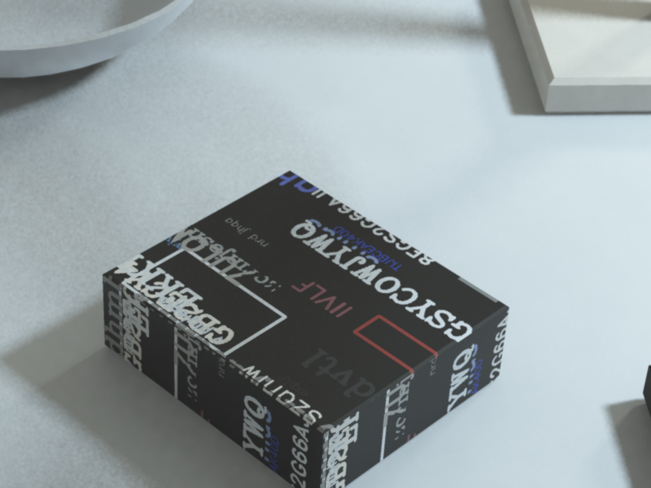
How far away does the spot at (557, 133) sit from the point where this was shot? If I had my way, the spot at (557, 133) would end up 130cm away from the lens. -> about 63.8cm
